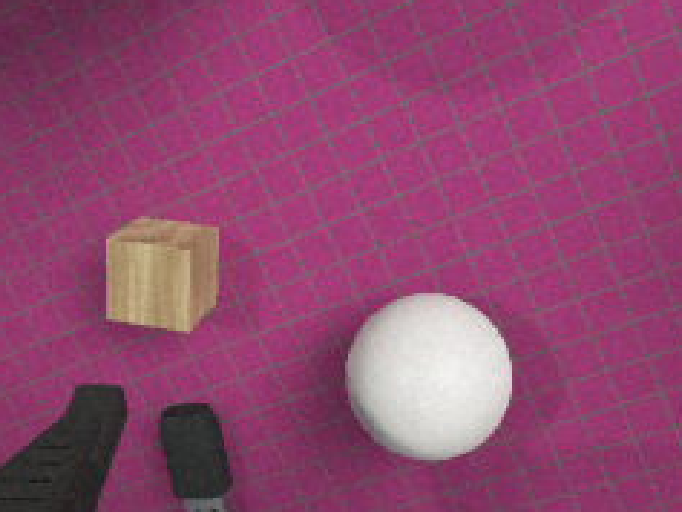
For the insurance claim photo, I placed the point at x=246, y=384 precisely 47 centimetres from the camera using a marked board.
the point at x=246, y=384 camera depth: 47 centimetres
